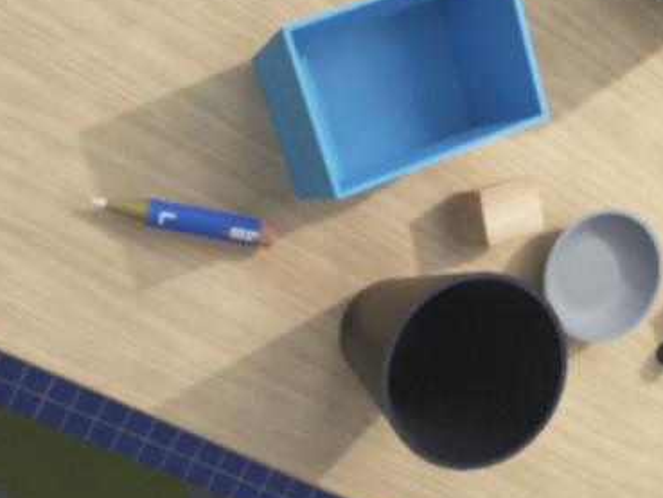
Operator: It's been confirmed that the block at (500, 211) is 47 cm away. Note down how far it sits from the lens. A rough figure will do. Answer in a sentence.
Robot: I'll go with the given 47 cm.
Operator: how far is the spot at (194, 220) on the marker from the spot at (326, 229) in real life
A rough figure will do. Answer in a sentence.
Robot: I get 10 cm.
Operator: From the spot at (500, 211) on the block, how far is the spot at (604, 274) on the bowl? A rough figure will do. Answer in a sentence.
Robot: I get 13 cm.
